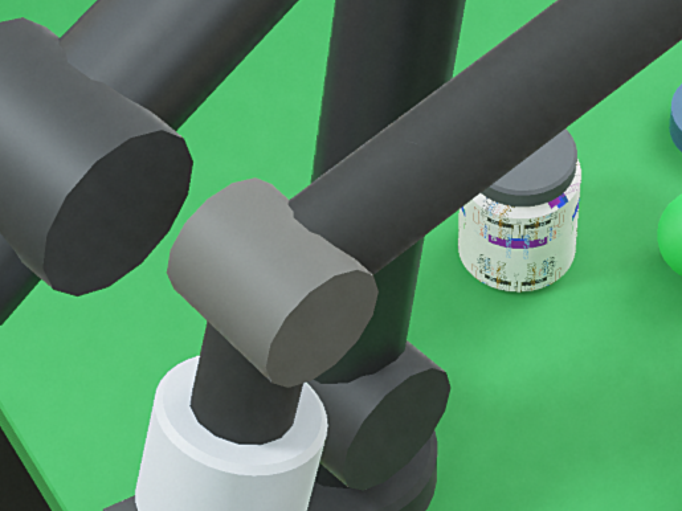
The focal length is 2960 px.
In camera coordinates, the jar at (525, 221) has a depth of 1.77 meters.
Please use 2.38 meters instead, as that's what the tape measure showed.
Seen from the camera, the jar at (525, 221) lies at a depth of 2.38 meters.
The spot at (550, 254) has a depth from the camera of 2.42 meters.
